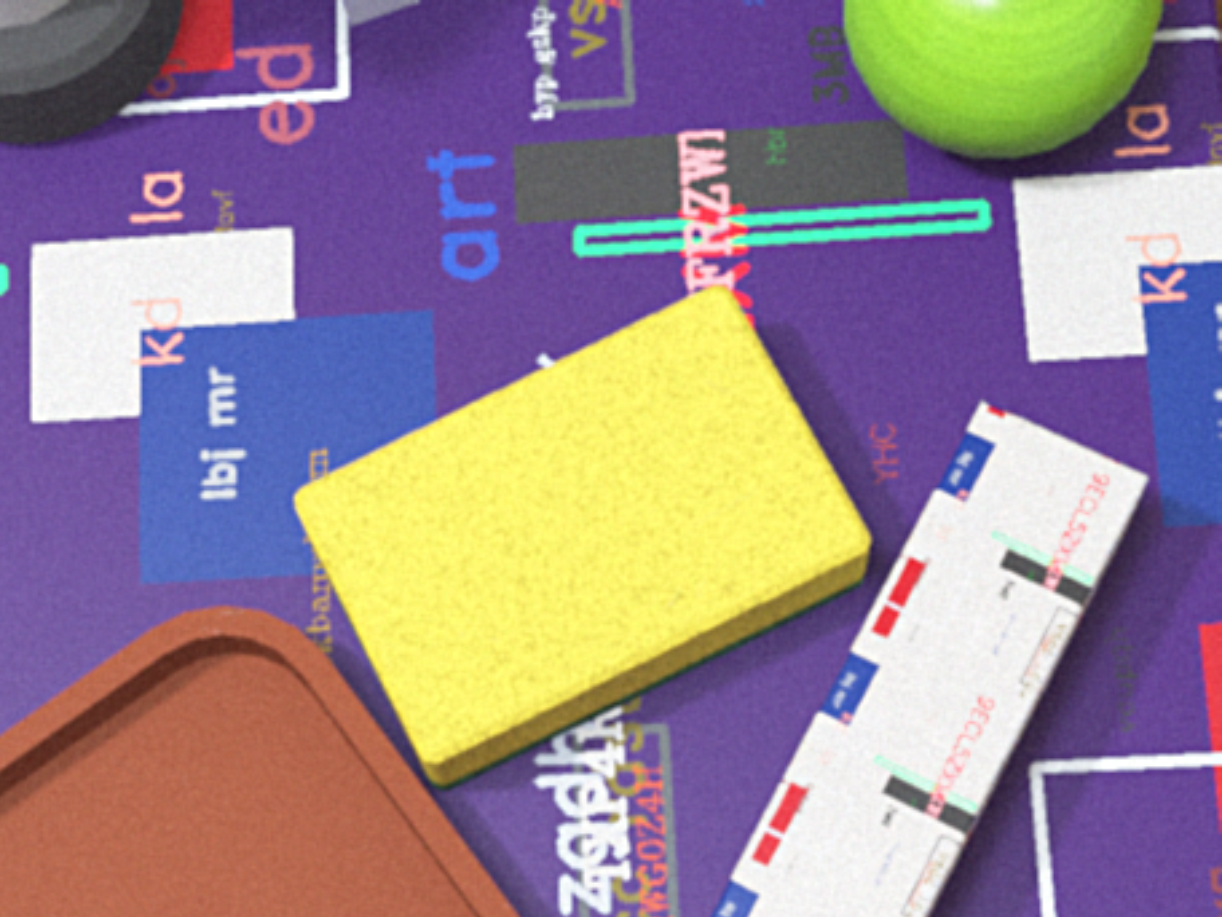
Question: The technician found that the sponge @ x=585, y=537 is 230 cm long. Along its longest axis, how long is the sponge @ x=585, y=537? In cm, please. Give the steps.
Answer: 230 cm can't be right, so I'll go by the picture.
Depth ≈ 67.9 cm
Edge pixels: (362, 646), (806, 425)
Span in the image = √((806 − 362)² + (646 − 425)²) = 496 px
Focal length ≈ 3000 px
True span = depth × span in the image / focal length = 67.9 × 496 / 3000 = 11.2 cm
